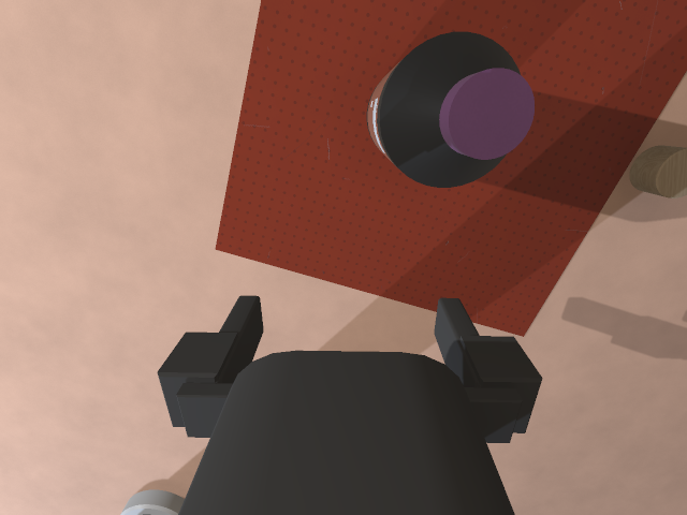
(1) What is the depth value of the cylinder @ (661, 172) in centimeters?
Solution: approximately 25.9 centimeters
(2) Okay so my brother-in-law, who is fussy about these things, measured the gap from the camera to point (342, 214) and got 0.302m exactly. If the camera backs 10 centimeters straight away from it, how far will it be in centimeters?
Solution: 40.2 centimeters
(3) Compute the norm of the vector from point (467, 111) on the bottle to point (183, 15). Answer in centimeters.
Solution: approximately 23.7 centimeters
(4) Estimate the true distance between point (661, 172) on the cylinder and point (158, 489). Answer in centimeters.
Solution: approximately 62.7 centimeters
